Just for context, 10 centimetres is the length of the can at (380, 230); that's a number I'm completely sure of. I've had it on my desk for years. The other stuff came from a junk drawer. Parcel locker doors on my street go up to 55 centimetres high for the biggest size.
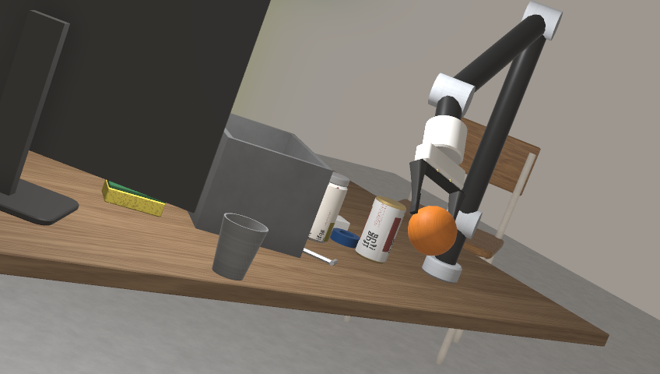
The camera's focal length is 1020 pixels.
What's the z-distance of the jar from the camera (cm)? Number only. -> 156
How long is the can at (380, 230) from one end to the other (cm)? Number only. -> 10
